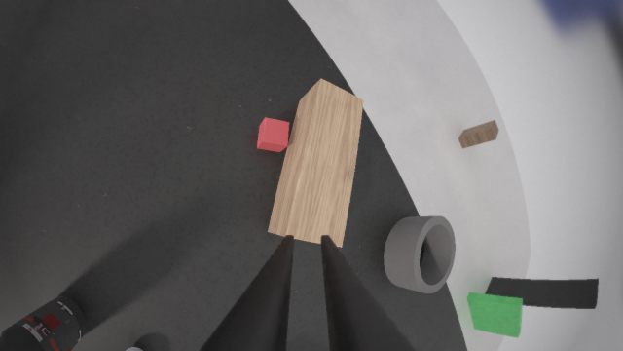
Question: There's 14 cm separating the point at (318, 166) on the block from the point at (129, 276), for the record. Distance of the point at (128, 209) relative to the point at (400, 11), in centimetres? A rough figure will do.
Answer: It comes to 203 cm.

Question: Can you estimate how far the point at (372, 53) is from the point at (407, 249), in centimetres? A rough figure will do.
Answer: 121 cm

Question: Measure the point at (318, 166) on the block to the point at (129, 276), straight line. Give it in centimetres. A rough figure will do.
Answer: That's given as 14 cm.

